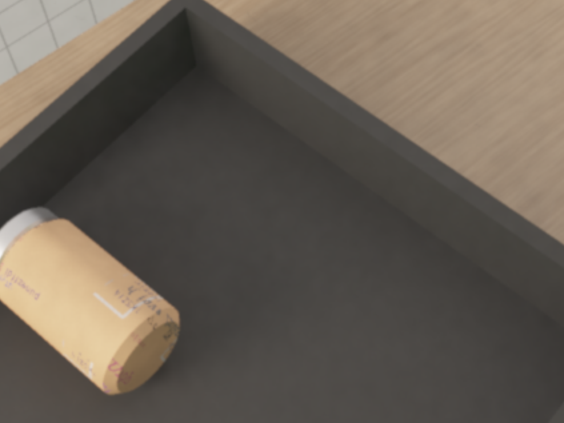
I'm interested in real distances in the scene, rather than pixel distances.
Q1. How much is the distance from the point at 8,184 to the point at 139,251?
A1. 10.1 centimeters or so.

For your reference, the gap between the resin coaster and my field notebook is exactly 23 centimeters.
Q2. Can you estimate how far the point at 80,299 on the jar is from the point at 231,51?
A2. Close to 21.5 centimeters.

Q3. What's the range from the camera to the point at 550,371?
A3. I'd estimate 76.6 centimeters.

